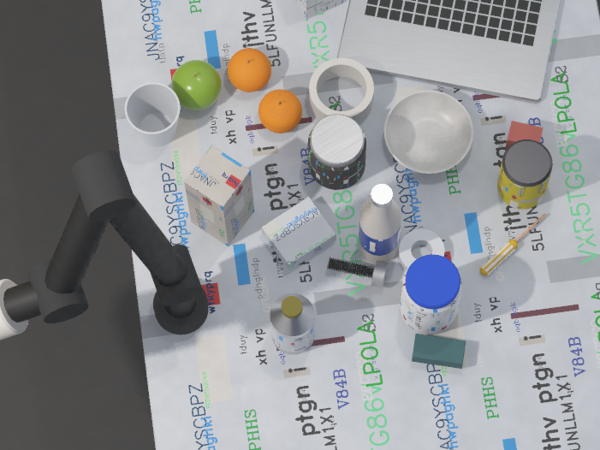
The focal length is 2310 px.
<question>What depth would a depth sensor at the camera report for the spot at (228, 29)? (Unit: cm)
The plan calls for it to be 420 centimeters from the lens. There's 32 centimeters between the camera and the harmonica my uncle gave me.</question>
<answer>357 centimeters</answer>
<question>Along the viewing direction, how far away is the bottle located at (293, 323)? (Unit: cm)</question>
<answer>329 centimeters</answer>
